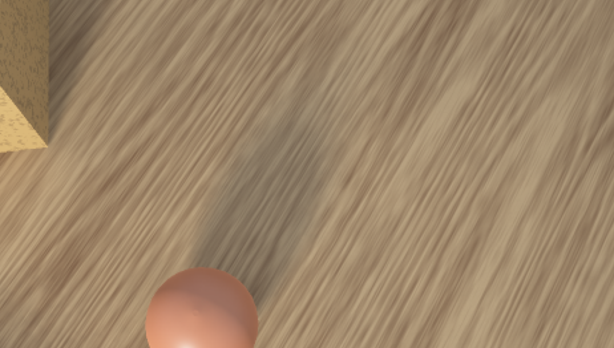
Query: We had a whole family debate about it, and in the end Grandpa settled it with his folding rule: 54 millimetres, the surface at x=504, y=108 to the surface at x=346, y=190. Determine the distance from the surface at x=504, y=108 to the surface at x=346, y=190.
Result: 54 millimetres
